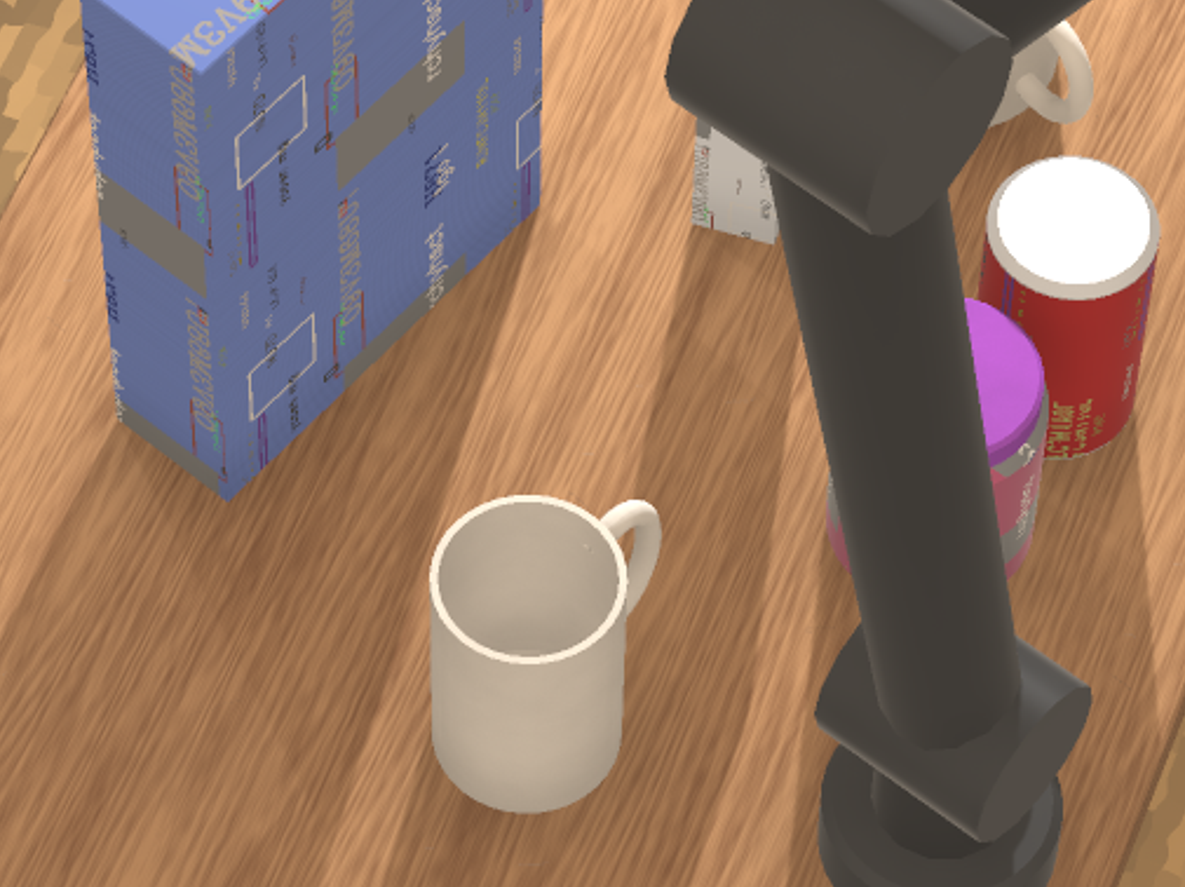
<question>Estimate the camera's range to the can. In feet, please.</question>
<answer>8 ft.</answer>
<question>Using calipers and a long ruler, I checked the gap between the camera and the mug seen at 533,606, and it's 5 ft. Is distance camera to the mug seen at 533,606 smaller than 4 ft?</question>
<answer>no</answer>
